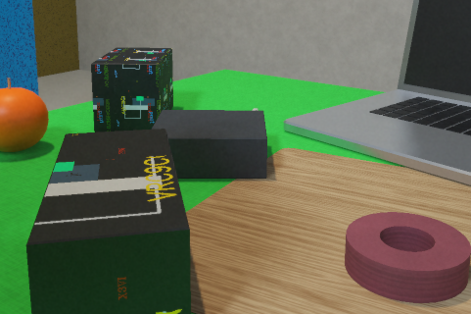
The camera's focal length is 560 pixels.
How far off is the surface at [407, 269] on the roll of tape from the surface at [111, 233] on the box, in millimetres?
155 mm or so.

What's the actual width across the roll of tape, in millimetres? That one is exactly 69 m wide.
I think there's been a mix-up: it looks like 69 mm, not 69 m.

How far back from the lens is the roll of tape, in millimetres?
The camera is 295 mm from the roll of tape.

